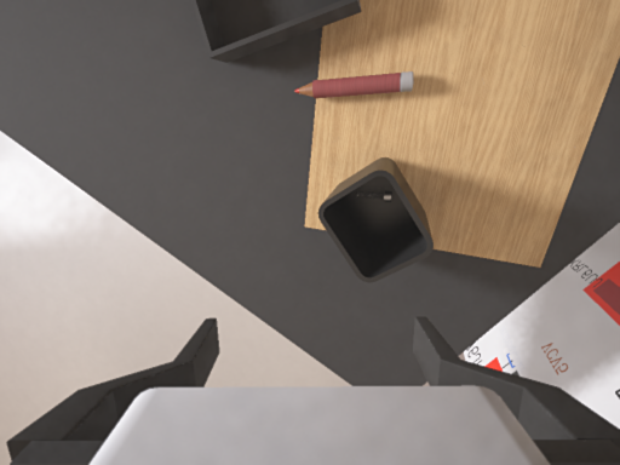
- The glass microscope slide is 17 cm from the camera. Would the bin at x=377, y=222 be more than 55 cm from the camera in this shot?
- no
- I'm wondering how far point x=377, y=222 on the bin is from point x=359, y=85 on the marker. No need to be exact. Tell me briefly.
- The distance is about 15 cm.
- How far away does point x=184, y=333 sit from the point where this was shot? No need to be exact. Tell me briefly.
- I'd say 142 cm.
